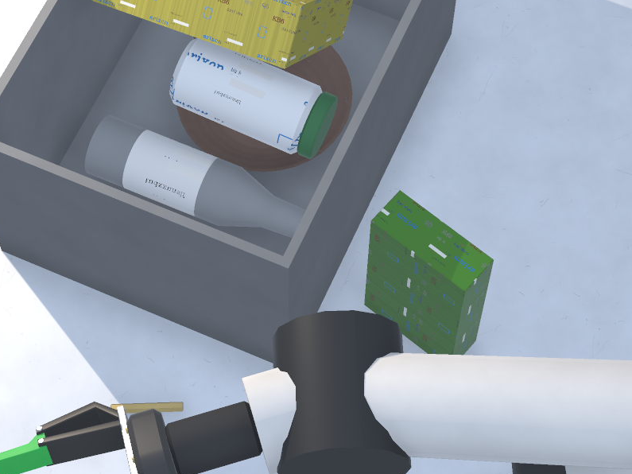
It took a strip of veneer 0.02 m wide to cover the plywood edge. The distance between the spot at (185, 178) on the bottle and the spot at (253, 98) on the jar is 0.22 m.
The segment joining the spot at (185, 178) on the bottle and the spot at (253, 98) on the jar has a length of 0.22 m.
